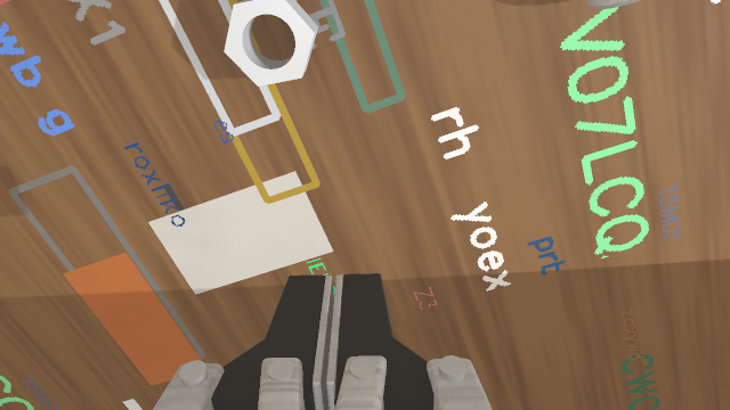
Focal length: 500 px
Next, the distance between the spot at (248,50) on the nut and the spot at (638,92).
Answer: 136 millimeters
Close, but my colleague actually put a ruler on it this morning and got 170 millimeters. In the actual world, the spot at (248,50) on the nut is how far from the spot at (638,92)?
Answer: 170 millimeters
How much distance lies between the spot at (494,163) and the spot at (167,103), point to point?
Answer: 154 millimeters
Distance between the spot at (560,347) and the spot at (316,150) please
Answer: 183 millimeters
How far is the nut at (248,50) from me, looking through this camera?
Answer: 203 millimeters
